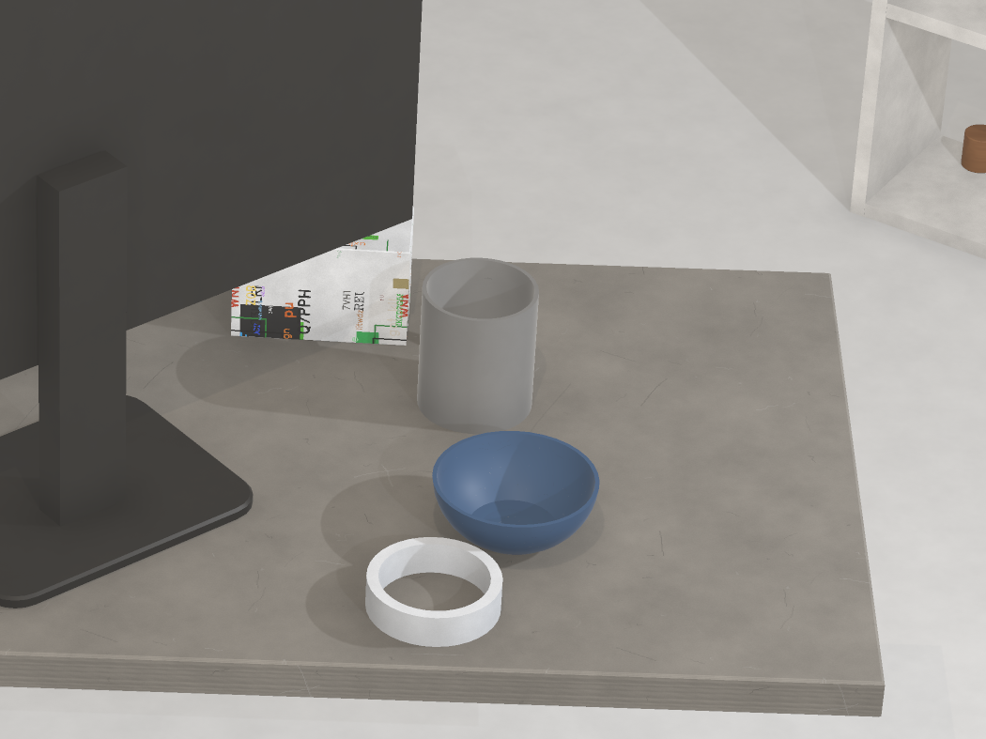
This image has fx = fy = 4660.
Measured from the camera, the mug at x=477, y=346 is 3.28 meters away.
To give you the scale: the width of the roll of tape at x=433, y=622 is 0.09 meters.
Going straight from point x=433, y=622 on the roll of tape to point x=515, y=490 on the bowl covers 0.18 meters.
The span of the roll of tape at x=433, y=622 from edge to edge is 0.09 meters.
